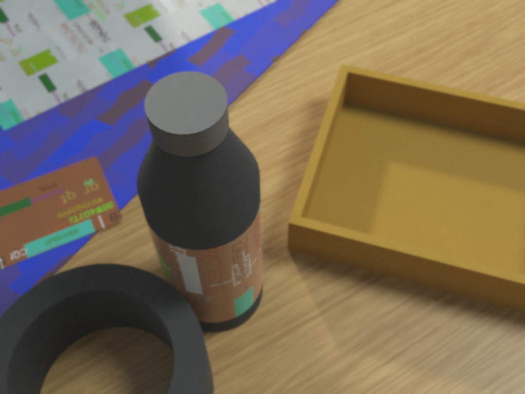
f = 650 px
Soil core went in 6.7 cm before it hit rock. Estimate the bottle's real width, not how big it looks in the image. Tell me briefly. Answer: The width across the bottle works out to 5 cm.
